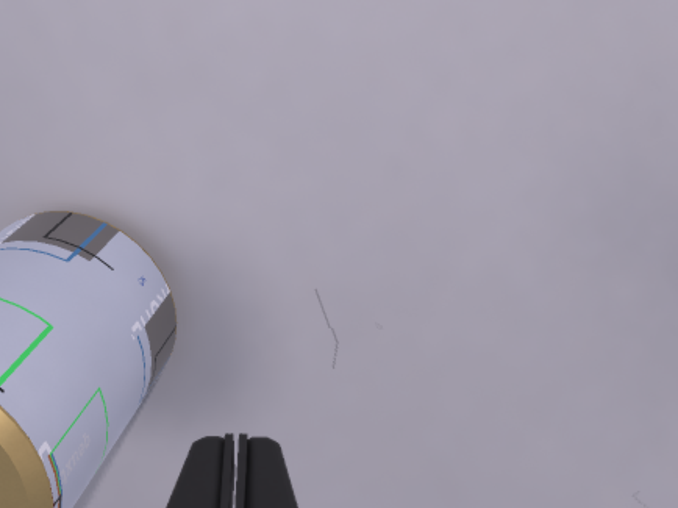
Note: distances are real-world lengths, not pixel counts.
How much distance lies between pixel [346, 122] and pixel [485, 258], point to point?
6.2 cm
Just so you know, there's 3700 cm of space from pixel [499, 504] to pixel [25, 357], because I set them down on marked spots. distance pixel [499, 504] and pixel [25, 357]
3700 cm can't be right. It looks like about 17.9 cm.
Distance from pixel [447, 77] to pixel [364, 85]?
2.5 cm
